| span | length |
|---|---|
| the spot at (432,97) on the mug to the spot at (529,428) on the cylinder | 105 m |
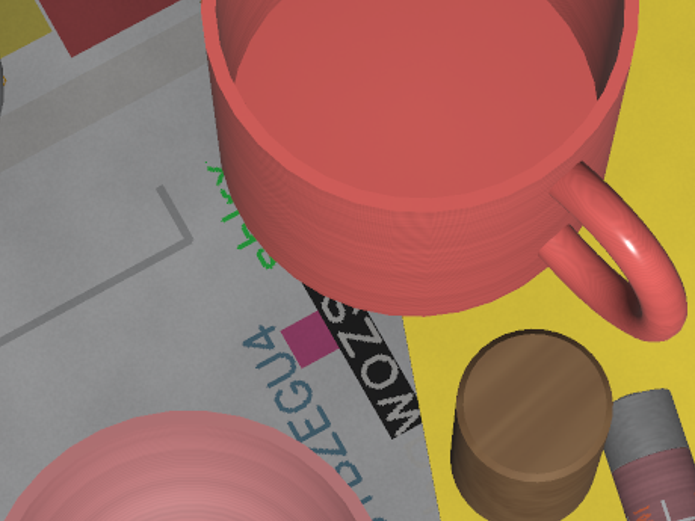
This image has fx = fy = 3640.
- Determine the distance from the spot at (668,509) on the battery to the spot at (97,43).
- ~173 mm.
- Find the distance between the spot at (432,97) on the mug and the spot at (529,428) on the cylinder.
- That 105 m doesn't fit this picture. I'd estimate 105 mm.
